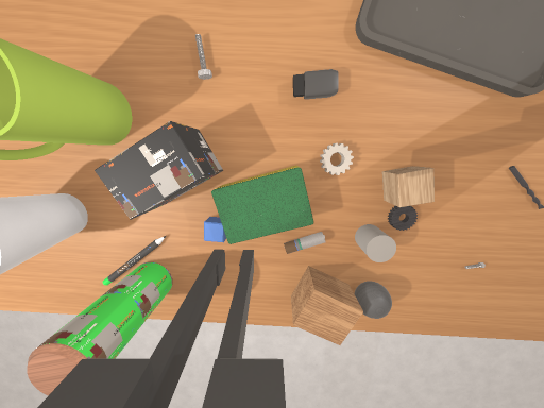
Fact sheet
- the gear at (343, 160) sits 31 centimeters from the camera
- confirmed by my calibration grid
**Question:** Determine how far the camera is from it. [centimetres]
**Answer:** The camera is 31 centimeters from the gear at (343, 160).

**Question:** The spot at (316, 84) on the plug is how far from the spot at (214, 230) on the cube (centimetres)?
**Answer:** It comes to 24.8 centimeters.

